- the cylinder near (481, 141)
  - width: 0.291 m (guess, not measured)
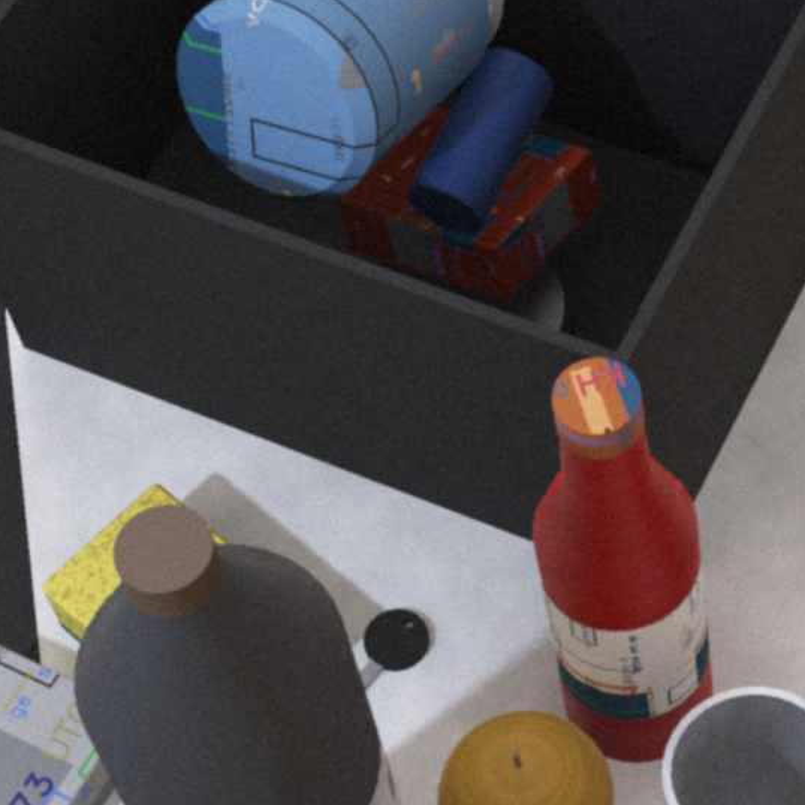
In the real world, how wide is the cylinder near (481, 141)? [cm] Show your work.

Distance ≈ 122.0 cm
Edge pixels: (447, 123), (517, 159)
Apparent size = √((517 - 447)² + (159 - 123)²) = 79 px
Focal length ≈ 3010 px
Physical size = distance · apparent size / focal length = 122.0 · 79 / 3010 = 3.2 cm
